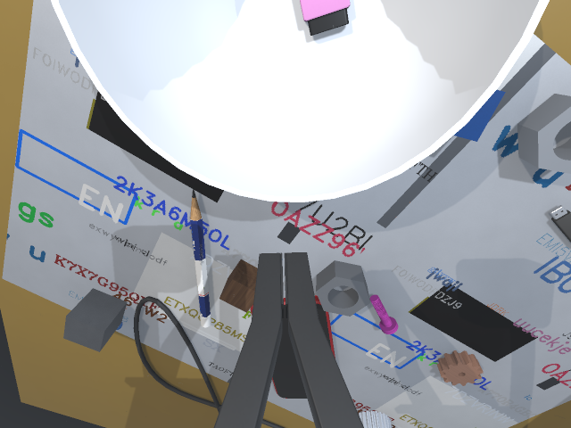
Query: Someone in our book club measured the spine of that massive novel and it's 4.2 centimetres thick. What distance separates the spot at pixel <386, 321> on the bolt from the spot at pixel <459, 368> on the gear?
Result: 9.1 centimetres
